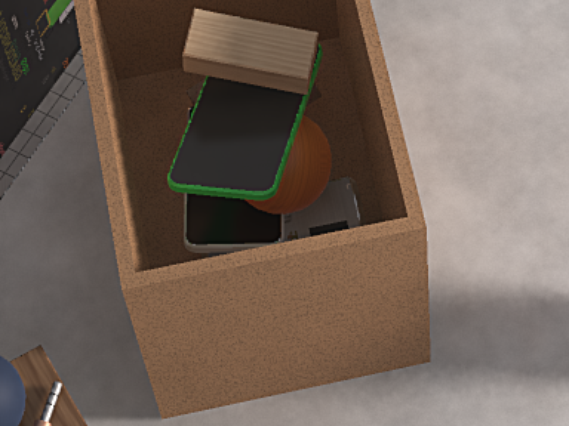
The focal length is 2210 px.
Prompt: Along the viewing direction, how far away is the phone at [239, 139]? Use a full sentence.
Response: In camera coordinates, the phone at [239, 139] has a depth of 5.1 ft.

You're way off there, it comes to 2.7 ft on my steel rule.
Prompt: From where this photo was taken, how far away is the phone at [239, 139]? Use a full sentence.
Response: Measured from the camera, the phone at [239, 139] is 2.7 ft away.

